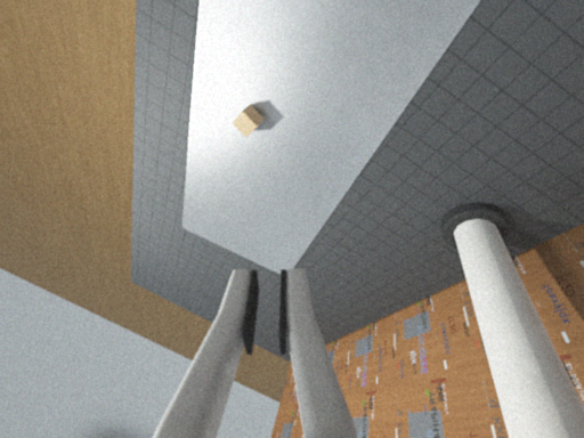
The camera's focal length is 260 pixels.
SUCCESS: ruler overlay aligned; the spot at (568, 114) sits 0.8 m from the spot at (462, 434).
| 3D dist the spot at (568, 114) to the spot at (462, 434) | 0.8 m. |
